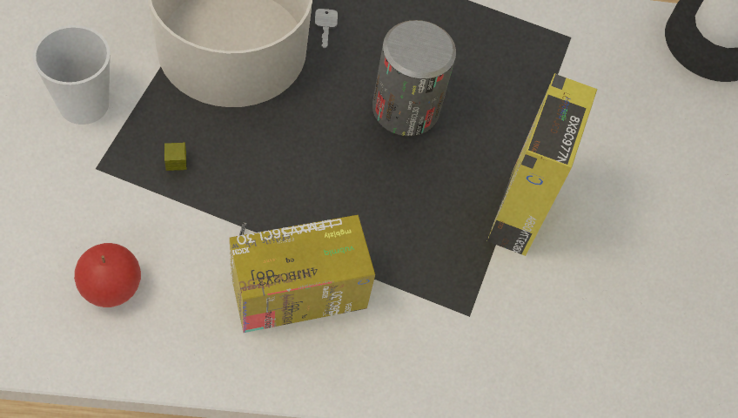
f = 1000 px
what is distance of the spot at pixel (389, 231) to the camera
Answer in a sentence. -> The depth is 1.014 m.
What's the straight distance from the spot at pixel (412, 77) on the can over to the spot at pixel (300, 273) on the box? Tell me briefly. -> About 0.231 m.
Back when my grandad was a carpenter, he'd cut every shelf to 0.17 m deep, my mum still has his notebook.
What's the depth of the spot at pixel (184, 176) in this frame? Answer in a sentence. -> That's 1.022 m.
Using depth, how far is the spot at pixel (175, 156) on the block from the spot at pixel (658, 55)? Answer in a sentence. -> That's roughly 0.572 m.
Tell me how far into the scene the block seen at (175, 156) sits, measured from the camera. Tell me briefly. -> Depth: 1.008 m.
